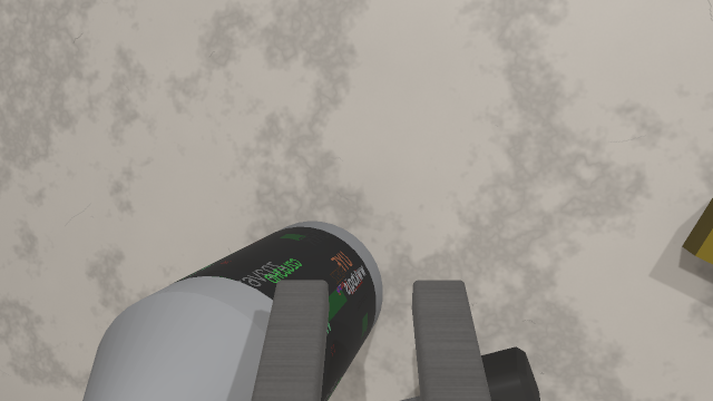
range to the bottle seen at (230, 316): 152 millimetres
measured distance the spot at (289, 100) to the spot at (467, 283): 114 millimetres
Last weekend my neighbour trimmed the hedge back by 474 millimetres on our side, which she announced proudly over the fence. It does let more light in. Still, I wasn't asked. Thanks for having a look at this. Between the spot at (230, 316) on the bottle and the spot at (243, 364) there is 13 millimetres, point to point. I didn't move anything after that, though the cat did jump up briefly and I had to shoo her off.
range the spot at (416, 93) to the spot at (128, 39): 138 millimetres
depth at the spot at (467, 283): 244 millimetres
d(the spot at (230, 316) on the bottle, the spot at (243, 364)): 13 millimetres
